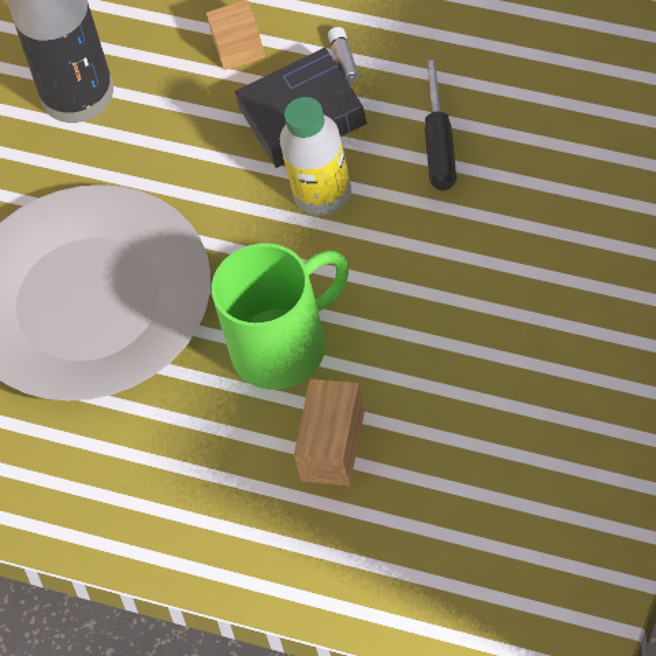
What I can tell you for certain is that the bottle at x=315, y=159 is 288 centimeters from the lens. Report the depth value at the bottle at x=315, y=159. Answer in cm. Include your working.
Distance from the camera ≈ 288.0 cm (given)
Answer: 288.0 cm
